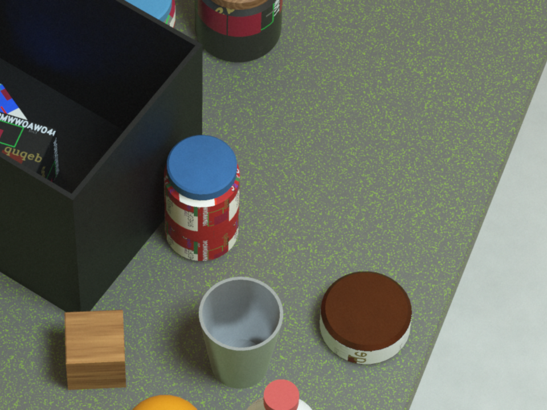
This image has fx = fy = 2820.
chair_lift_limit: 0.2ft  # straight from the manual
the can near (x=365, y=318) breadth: 0.3ft
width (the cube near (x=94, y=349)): 0.2ft
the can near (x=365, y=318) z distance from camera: 8.6ft
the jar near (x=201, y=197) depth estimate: 8.5ft
